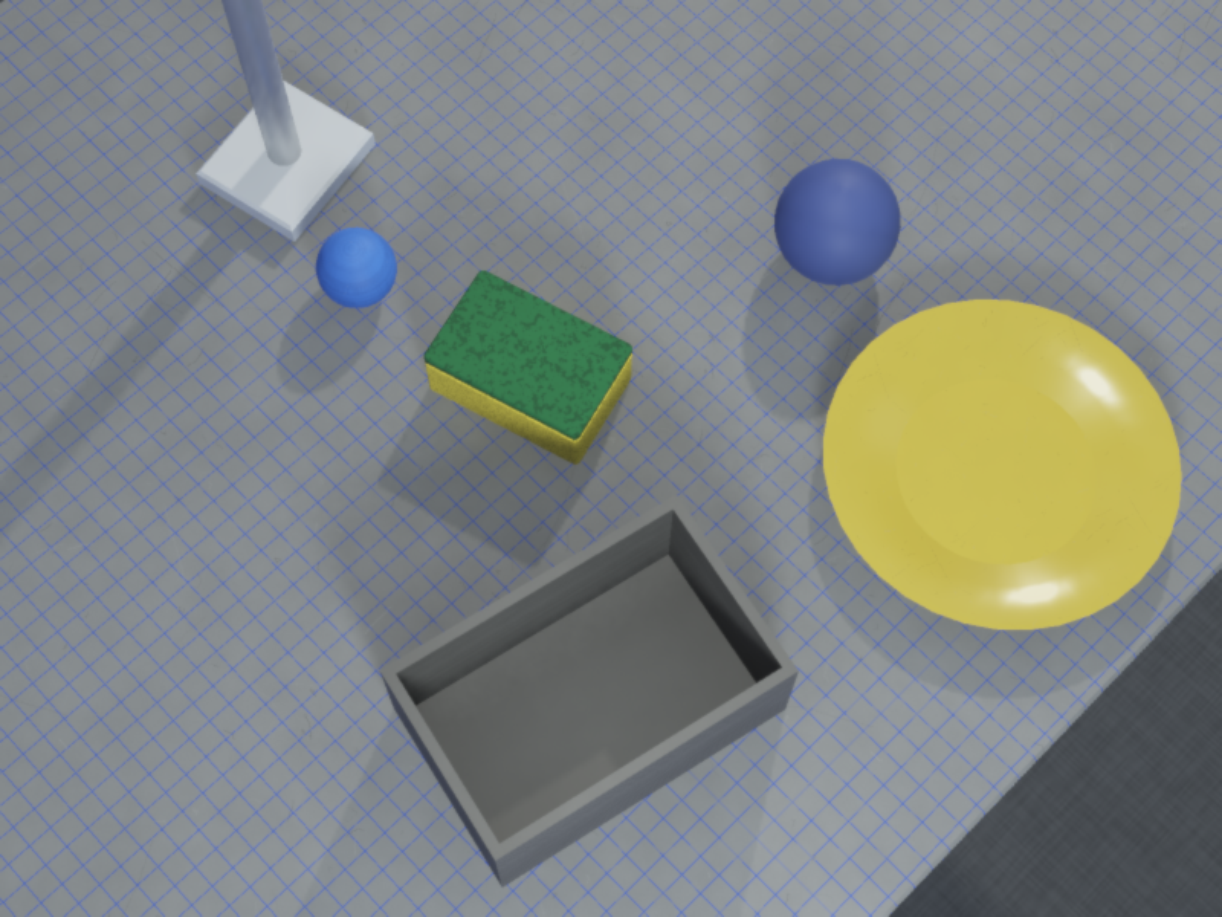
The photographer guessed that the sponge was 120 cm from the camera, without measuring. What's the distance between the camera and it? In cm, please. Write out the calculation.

True span ≈ 9.6 cm
Edges: (446, 322), (611, 409)
Apparent span = √((611 - 446)² + (409 - 322)²) = 187 px
Focal length ≈ 1910 px
Distance from the camera = focal length × true span / apparent span = 1910 × 9.6 / 187 = 98.1 cm
